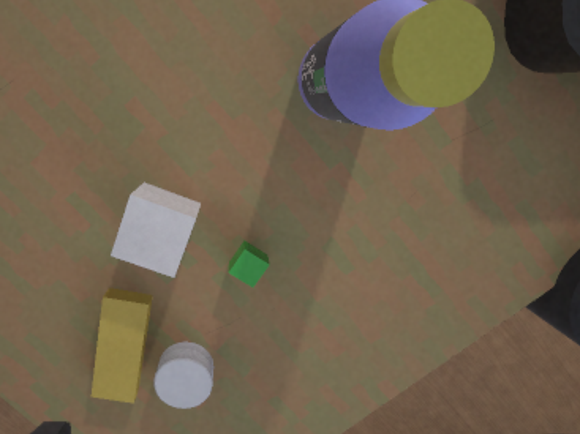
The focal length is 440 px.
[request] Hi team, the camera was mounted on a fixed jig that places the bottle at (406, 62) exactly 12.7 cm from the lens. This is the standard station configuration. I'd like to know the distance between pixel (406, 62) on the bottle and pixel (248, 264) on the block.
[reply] 15.5 cm
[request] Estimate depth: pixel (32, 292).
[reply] 26 cm
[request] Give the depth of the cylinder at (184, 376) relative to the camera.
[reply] 26.4 cm
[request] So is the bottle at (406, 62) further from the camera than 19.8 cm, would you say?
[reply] no
